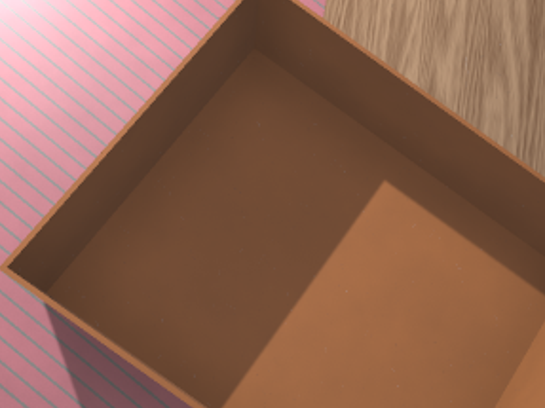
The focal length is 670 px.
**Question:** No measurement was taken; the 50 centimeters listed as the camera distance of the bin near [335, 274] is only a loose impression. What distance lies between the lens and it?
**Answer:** about 40.8 centimeters

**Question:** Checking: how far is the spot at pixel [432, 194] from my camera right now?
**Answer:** about 42.8 centimeters

